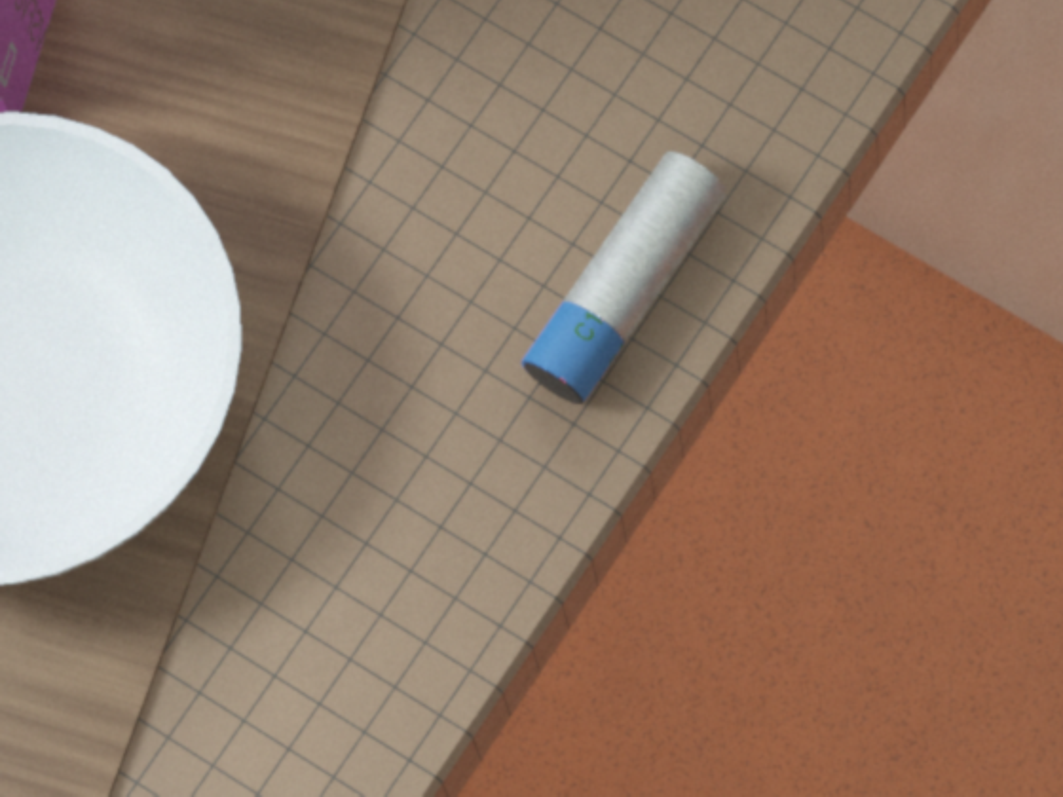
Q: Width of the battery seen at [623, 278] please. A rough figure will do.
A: approximately 2 cm
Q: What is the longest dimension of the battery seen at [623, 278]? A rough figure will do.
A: approximately 7 cm
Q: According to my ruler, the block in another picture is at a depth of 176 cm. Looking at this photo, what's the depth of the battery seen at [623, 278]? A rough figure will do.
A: approximately 106 cm
